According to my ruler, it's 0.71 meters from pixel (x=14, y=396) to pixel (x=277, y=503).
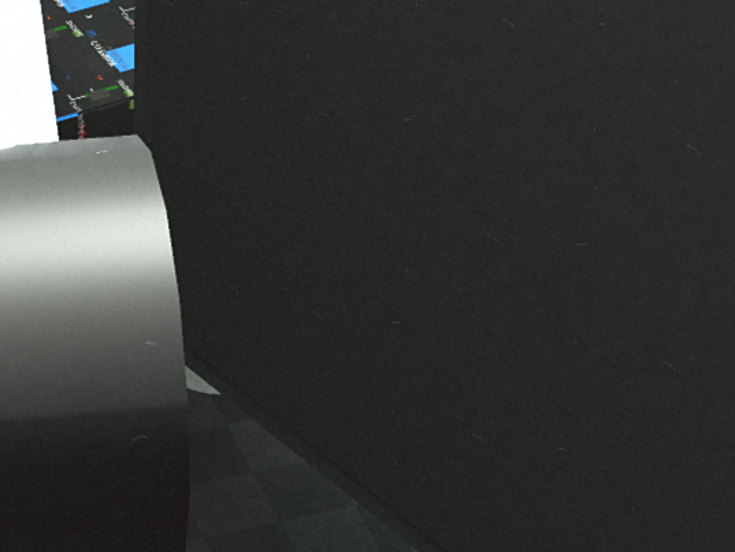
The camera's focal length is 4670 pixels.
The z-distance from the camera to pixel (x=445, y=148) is 1.195 meters.
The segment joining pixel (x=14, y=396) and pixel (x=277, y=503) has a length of 0.71 meters.
